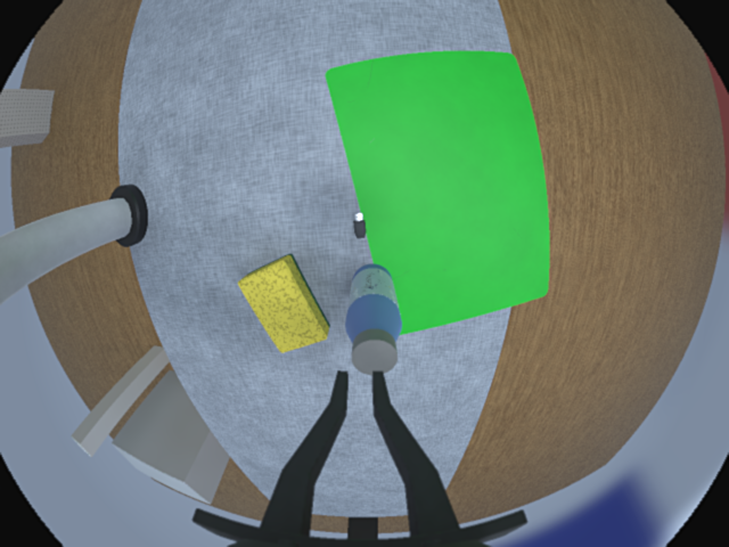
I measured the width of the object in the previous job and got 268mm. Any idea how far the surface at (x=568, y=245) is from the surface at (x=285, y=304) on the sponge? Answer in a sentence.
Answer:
That's roughly 1194mm.
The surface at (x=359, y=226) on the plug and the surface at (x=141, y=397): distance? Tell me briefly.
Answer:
Approximately 2427mm.
